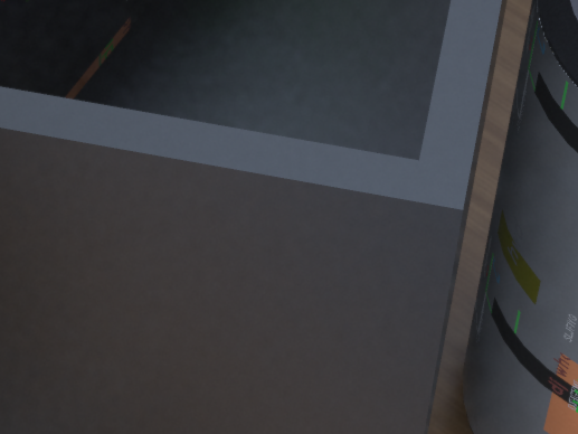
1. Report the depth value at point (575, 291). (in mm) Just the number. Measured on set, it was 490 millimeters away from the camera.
490
